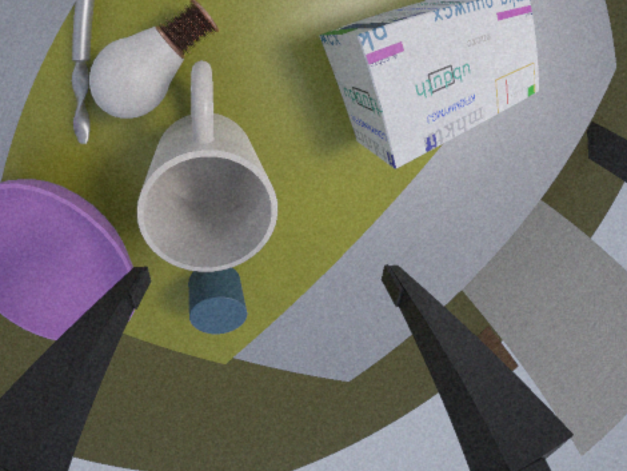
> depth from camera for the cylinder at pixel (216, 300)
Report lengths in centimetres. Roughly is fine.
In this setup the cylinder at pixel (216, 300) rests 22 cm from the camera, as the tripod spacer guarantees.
The camera is 22 cm from the cylinder at pixel (216, 300).
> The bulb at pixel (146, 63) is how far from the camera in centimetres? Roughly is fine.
That's 11 cm.
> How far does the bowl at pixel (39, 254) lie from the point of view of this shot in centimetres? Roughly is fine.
The depth is 18 cm.
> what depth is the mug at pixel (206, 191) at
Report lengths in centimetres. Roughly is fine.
That's 21 cm.
